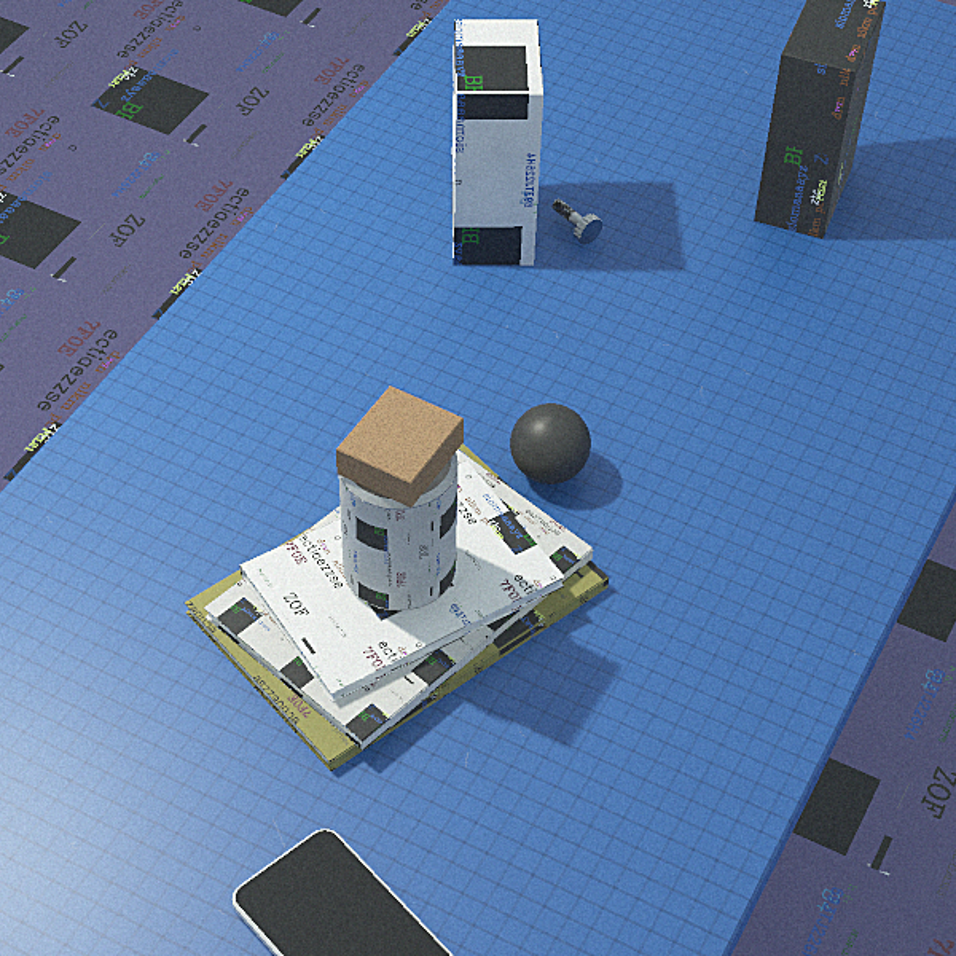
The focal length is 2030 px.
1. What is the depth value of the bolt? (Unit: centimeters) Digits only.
158
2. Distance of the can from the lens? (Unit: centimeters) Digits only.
126
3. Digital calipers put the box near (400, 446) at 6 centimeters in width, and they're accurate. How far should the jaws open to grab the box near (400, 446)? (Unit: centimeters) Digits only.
6
